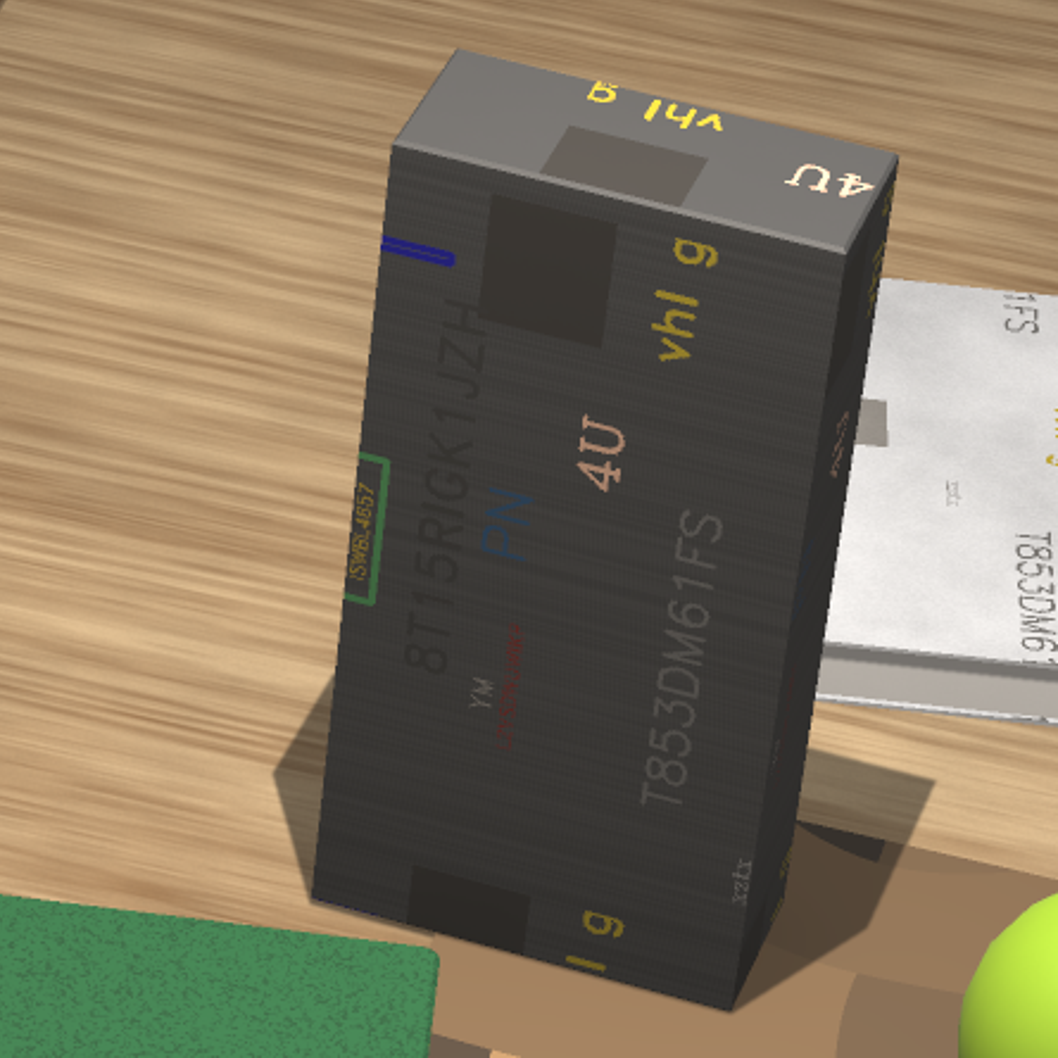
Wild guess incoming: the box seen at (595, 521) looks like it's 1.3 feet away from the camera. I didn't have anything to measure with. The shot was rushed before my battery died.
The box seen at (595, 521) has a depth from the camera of 4 feet.
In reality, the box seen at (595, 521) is 0.3 feet wide.
